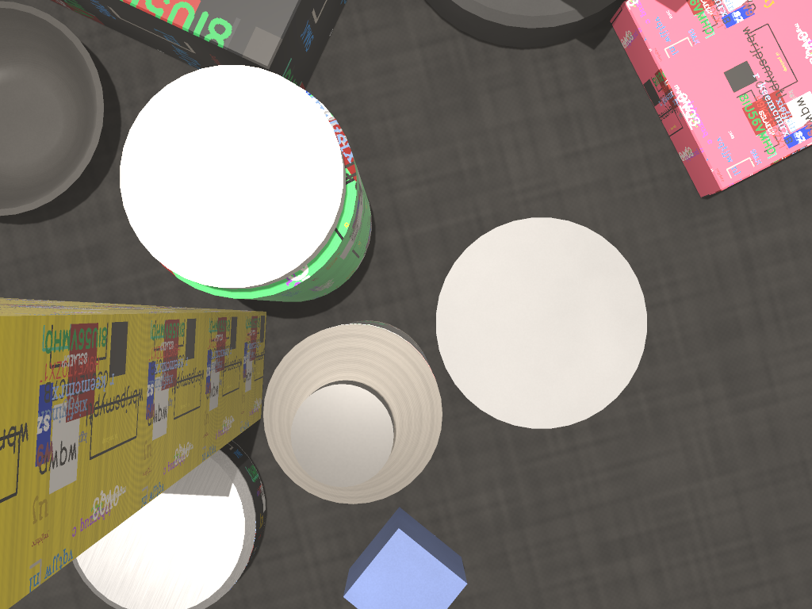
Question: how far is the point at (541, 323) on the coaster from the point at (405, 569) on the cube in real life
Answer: Around 130 mm, point to point.

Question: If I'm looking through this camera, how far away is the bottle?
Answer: Estimated at 239 mm.

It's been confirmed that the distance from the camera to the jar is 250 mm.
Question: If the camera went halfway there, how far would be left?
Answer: That would be 125 mm.

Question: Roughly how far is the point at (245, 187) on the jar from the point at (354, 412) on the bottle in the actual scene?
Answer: 76 mm

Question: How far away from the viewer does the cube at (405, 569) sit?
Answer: 357 mm from the camera.

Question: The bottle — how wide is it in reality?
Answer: 61 mm

